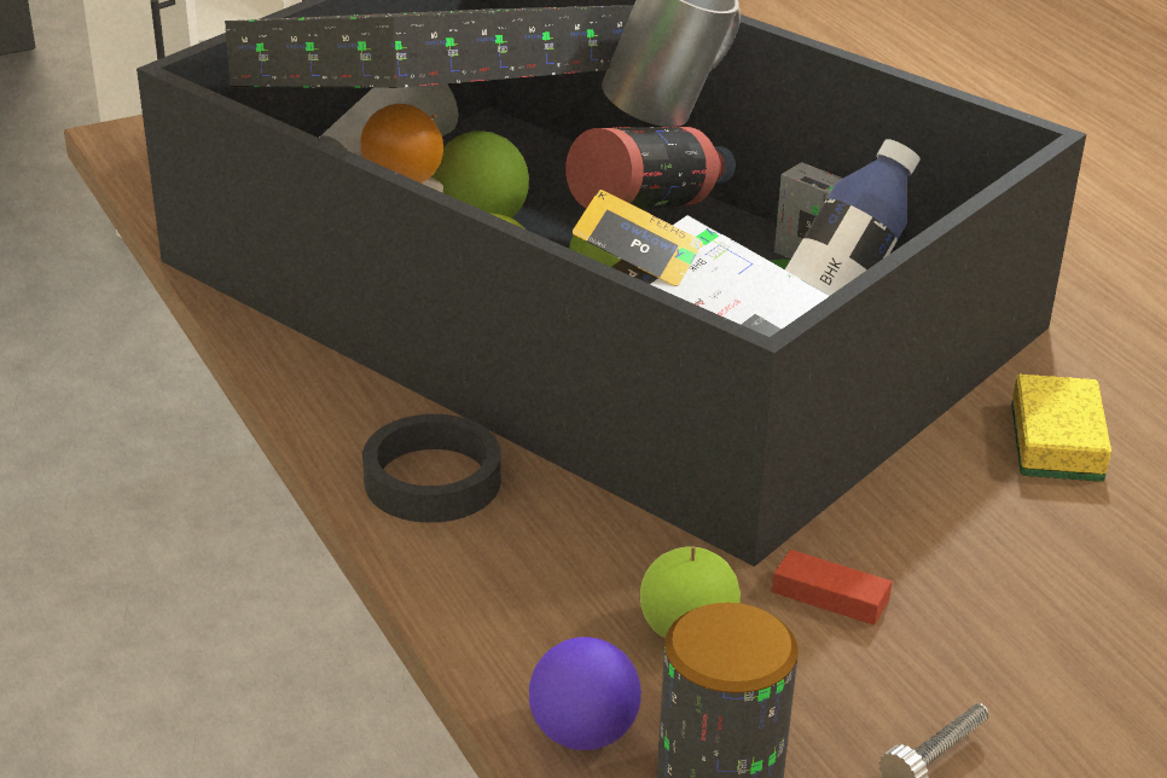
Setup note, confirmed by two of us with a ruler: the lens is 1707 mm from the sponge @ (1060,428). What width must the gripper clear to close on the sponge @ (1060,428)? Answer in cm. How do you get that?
Depth = 170.7 cm (as stated)
Edges: (1013, 424), (1106, 431)
Apparent size = √((1106 - 1013)² + (431 - 424)²) = 93 px
Focal length ≈ 1960 px
Physical size = depth × apparent size / focal length = 170.7 × 93 / 1960 = 8.1 cm
